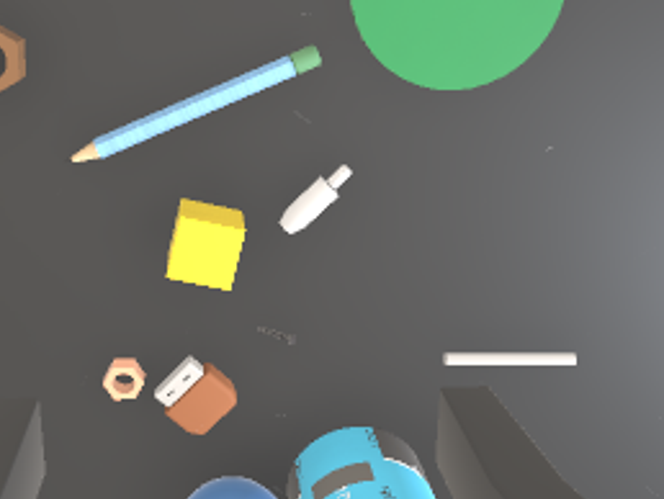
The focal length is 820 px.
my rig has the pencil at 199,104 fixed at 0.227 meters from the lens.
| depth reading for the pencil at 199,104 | 0.227 meters. |
